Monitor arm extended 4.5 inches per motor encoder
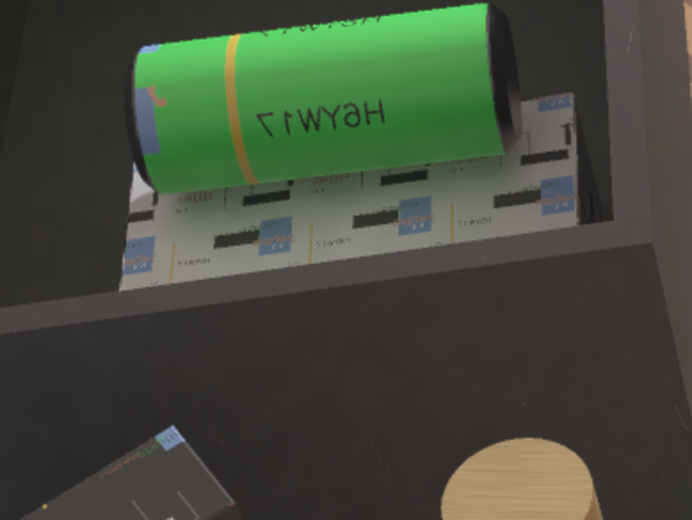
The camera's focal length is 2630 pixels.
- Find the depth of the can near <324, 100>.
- 35.6 inches
